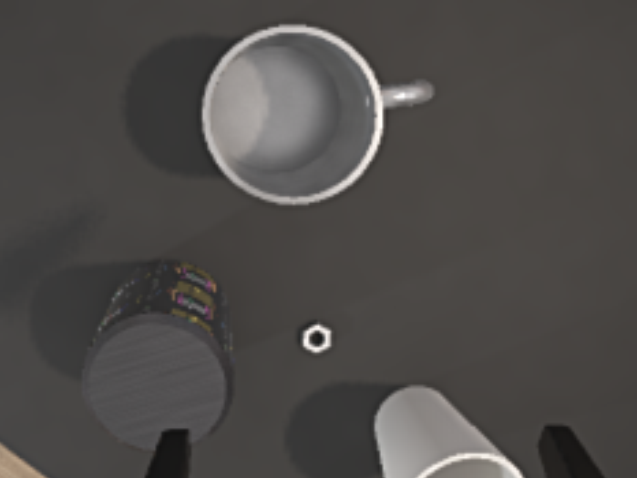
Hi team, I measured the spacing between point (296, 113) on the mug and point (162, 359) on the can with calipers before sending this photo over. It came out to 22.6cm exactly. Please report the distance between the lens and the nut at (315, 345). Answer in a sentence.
The nut at (315, 345) is at a depth of 59.2cm.

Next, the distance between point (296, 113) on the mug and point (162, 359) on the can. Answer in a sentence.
The direct distance between point (296, 113) on the mug and point (162, 359) on the can works out to 22.6cm.

